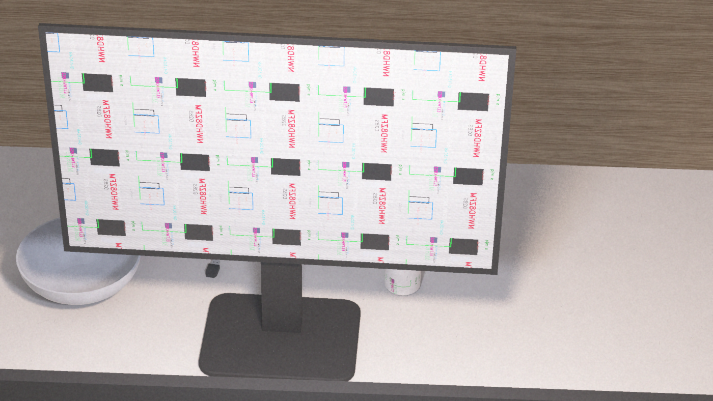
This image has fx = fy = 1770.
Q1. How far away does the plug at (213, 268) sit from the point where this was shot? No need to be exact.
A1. 2.6m

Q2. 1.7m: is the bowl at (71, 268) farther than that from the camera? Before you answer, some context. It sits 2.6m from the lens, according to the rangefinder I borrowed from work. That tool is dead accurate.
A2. yes

